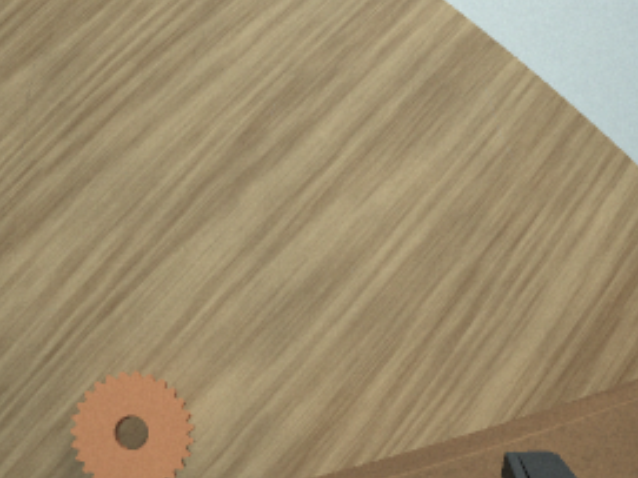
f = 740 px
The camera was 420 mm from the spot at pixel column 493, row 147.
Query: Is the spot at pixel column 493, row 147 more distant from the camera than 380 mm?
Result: Yep.
